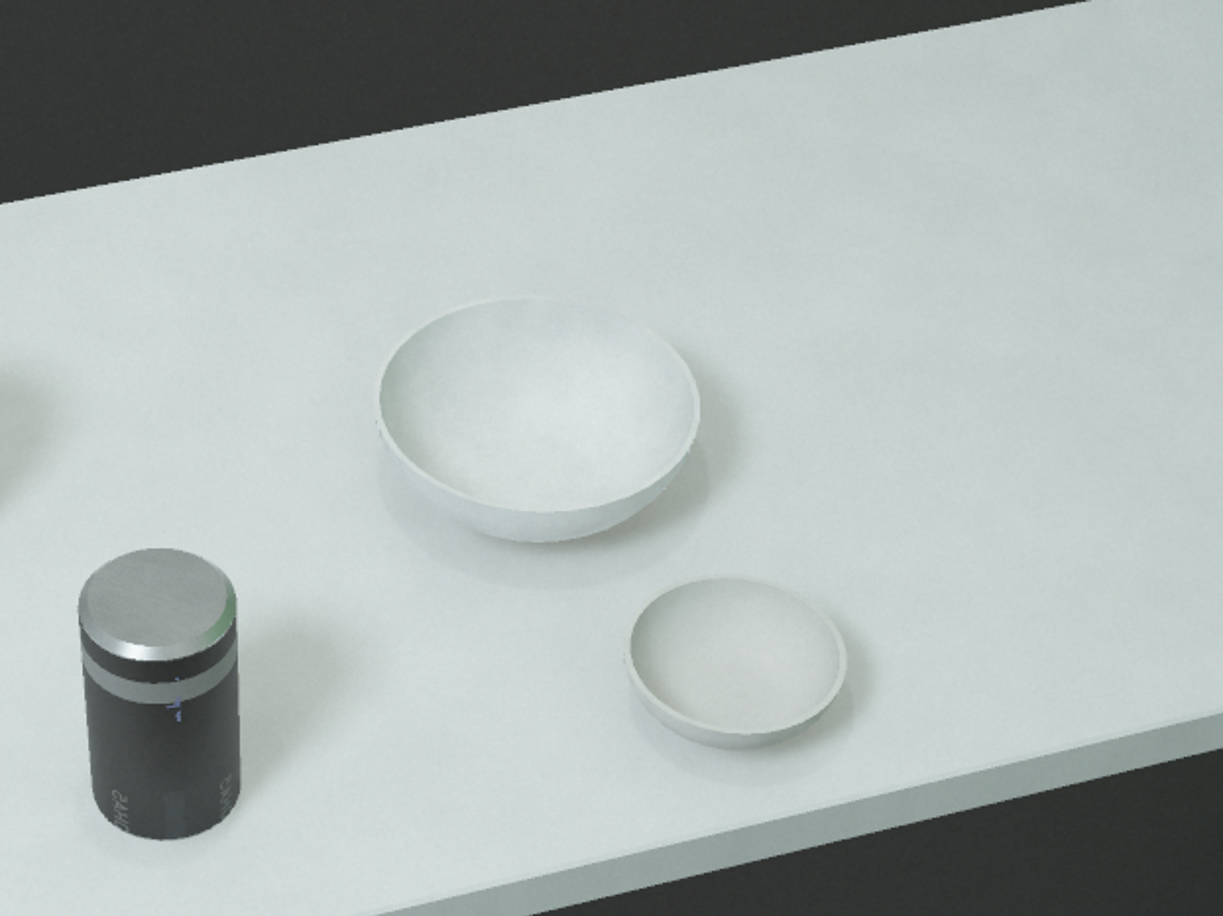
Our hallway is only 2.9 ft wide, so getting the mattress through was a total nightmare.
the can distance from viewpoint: 4.1 ft
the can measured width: 0.2 ft
